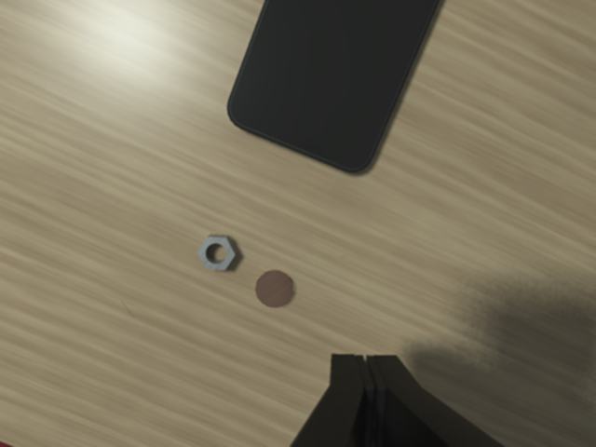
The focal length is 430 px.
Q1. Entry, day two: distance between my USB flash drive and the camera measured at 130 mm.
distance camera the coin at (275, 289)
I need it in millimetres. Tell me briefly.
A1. The camera depth at the coin at (275, 289) is 221 millimeters.

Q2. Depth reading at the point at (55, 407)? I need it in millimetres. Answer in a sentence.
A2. The range from the camera to the point at (55, 407) is 232 millimeters.

